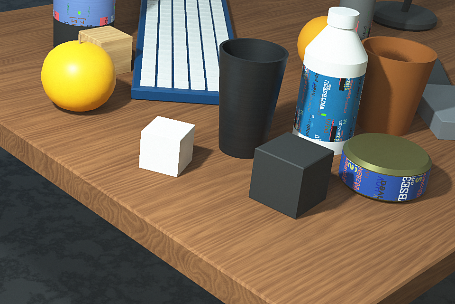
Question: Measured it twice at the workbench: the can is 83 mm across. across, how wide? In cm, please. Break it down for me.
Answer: Actual size = 8.3 cm (as stated)
So the width is 8.3 cm.
